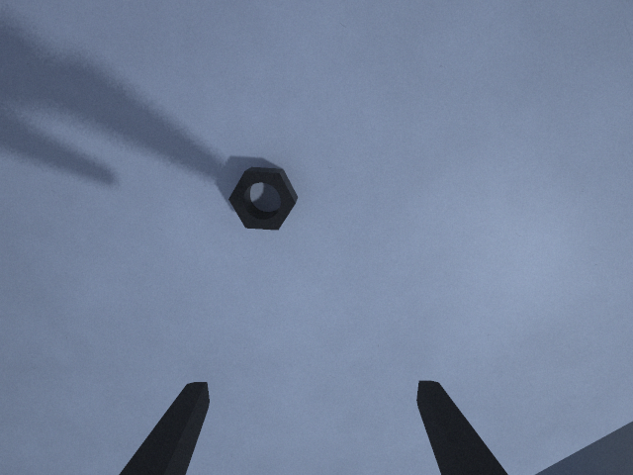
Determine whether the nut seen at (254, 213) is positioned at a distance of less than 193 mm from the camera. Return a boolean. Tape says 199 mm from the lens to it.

False

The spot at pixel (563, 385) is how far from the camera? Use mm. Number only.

247

